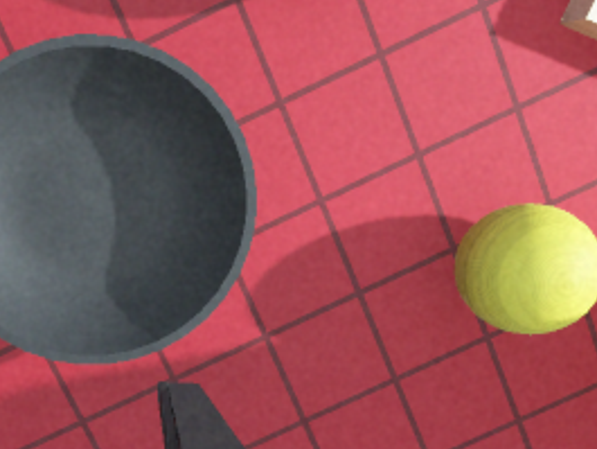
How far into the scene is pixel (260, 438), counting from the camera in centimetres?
Depth: 24 cm.
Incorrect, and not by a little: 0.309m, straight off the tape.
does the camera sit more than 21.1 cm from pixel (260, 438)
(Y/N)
Y.
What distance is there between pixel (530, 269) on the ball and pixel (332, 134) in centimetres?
Straight line: 8.9 cm.
